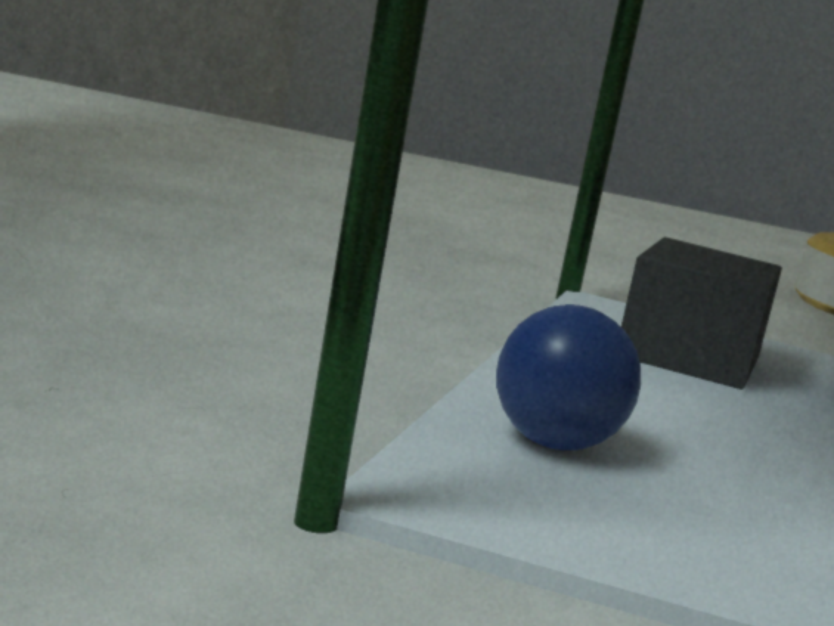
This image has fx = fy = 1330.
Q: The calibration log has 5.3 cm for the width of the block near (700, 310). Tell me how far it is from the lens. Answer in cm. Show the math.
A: Physical size = 5.3 cm (as stated)
Endpoints: (629, 293), (764, 328)
Size in the image = sqrt((764 - 629)**2 + (328 - 293)**2) = 139 px
Depth = focal length * physical size / size in the image = 1330 * 5.3 / 139 = 50.7 cm
